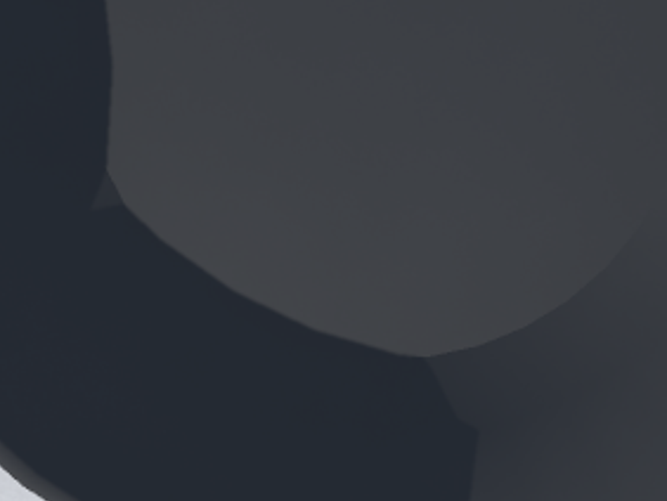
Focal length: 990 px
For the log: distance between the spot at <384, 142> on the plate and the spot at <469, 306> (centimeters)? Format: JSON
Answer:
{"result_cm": 3.2}
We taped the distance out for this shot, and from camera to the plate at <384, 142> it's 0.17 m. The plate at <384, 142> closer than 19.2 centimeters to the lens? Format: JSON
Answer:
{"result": true}
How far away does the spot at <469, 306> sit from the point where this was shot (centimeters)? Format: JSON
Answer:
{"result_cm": 17.4}
